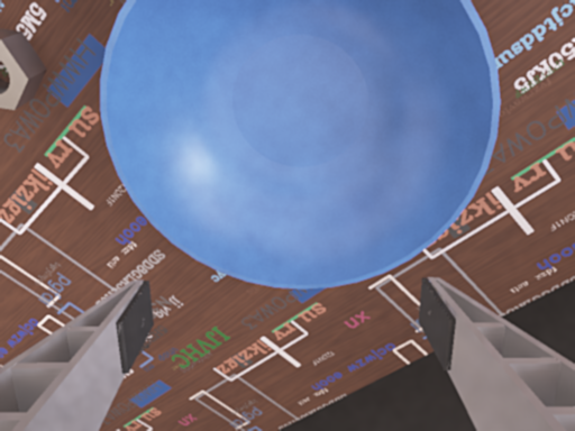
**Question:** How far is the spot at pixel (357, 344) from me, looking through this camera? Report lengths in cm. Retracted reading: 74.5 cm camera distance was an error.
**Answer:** 37.2

